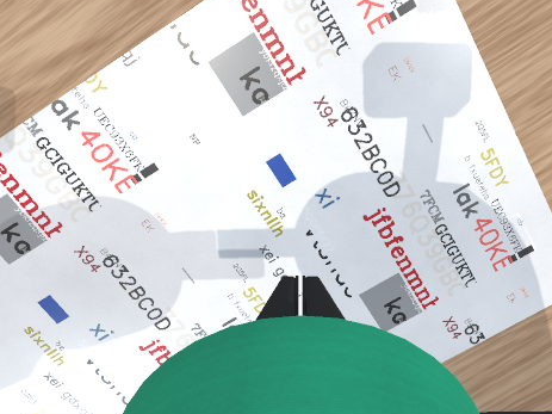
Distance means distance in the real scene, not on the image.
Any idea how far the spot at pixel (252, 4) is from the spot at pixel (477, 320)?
19 centimetres
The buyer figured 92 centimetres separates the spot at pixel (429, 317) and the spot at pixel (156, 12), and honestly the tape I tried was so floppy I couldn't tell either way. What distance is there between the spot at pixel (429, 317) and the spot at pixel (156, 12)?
19 centimetres
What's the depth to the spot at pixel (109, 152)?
21 centimetres
